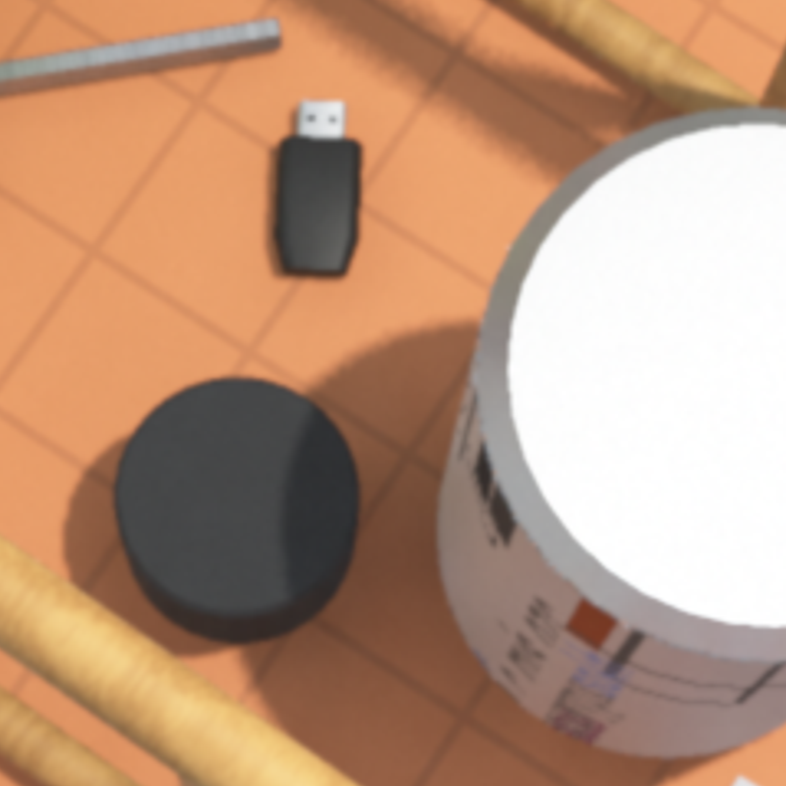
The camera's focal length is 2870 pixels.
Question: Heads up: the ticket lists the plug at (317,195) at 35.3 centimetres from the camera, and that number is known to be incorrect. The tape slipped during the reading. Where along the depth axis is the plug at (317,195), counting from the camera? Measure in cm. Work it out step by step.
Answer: Real span ≈ 1.4 cm
Endpoints: (278, 187), (361, 191)
Span in pixels = √((361 - 278)² + (191 - 187)²) = 83 px
Depth = focal length · real span / span in pixels = 2870 · 1.4 / 83 = 48.4 cm
